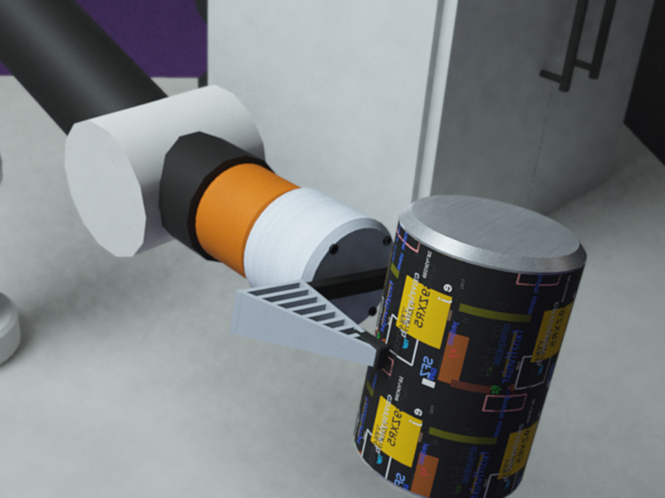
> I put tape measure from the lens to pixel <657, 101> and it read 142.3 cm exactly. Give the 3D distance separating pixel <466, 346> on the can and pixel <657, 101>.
Roughly 119.6 cm
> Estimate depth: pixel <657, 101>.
142.3 cm
